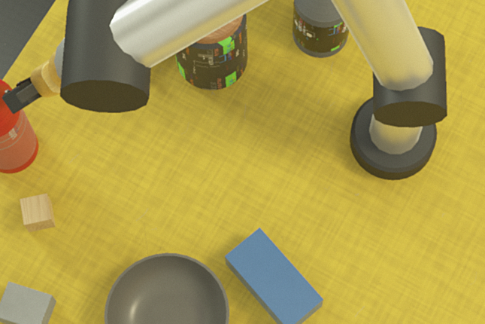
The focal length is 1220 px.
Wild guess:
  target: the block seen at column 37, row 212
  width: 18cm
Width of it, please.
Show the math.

Depth: about 132.5 cm
Opposite edges: (23, 215), (52, 210)
Span in the image = sqrt((52 - 23)^2 + (215 - 210)^2) = 29 px
Actual span = depth * span in the image / focal length = 132.5 * 29 / 1220 = 3.1 cm
